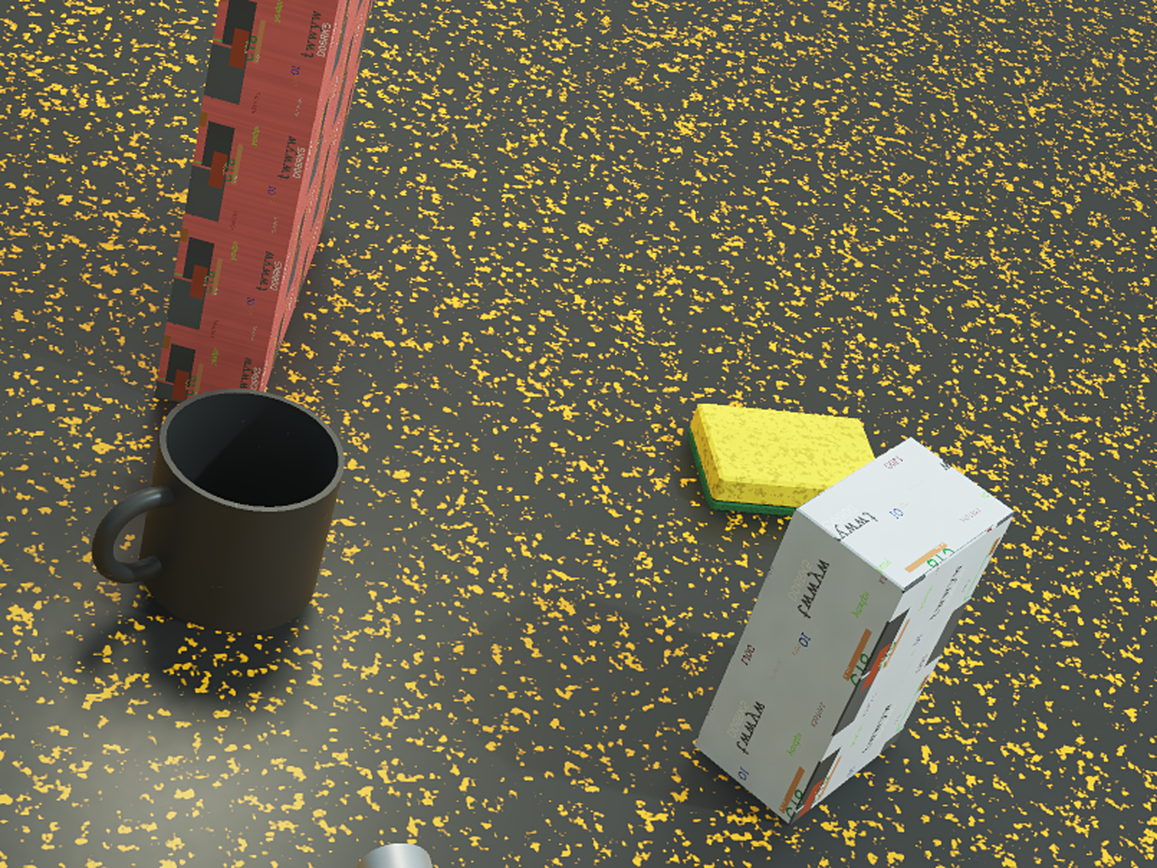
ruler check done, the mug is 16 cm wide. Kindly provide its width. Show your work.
Physical span = 16.0 cm (as stated)
No estimate is needed, so the answer is 16.0 cm.
